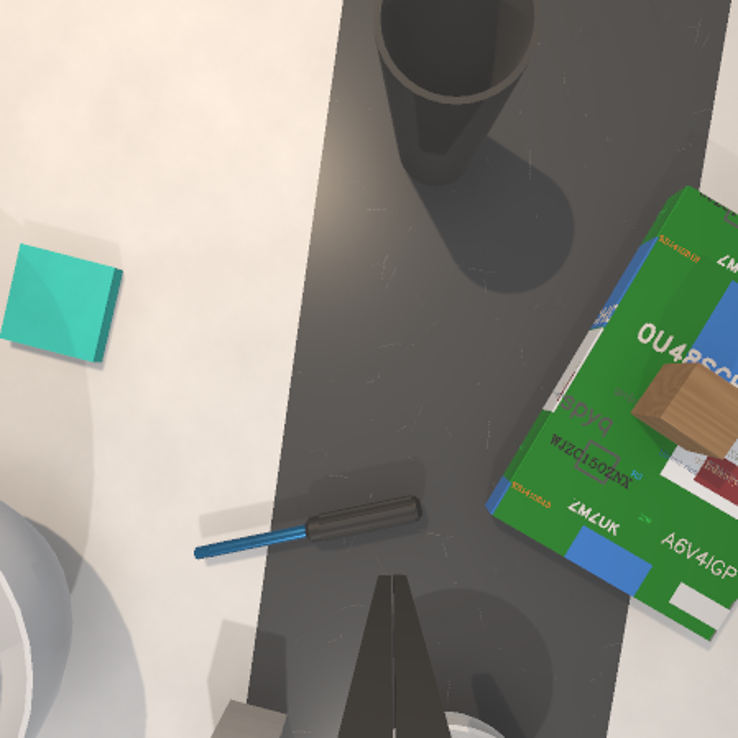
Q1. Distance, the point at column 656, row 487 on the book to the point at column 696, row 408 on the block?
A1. About 5.9 cm

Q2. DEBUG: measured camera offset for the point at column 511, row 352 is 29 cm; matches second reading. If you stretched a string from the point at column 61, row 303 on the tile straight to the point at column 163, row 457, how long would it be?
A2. About 11.6 cm

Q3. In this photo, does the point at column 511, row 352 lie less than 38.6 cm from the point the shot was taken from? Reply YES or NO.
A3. YES

